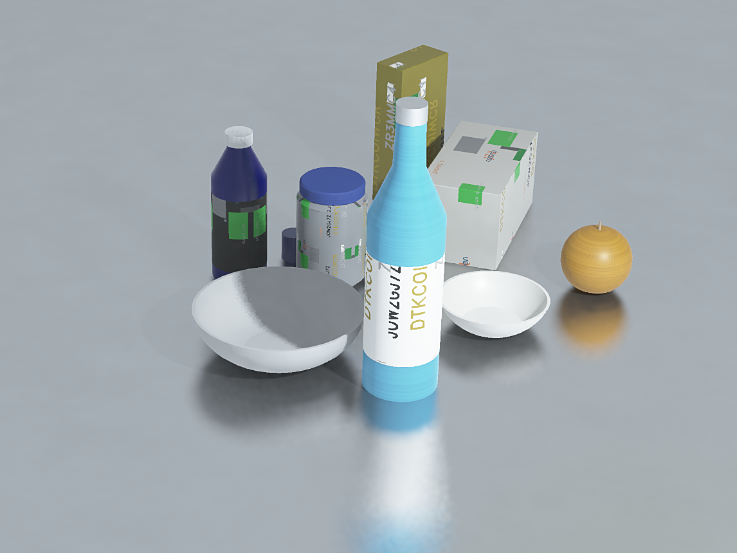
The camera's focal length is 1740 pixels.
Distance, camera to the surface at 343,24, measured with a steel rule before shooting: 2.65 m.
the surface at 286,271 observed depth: 1.84 m
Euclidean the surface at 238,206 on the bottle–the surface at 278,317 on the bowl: 0.13 m
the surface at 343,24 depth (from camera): 2.65 m
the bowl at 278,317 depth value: 1.84 m
